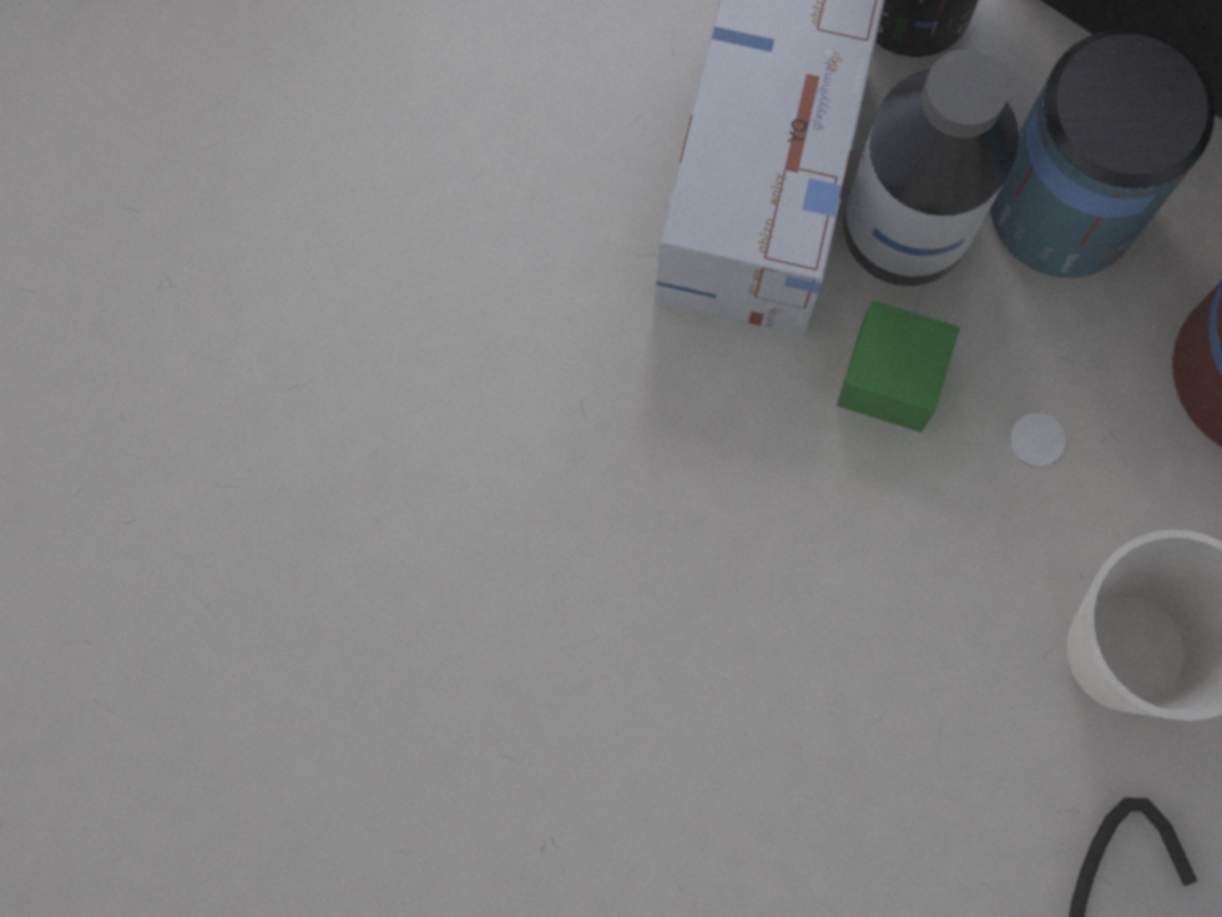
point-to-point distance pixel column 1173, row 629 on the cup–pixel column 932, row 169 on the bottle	23 centimeters
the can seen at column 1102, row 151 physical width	6 centimeters
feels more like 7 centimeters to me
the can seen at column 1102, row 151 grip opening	6 centimeters
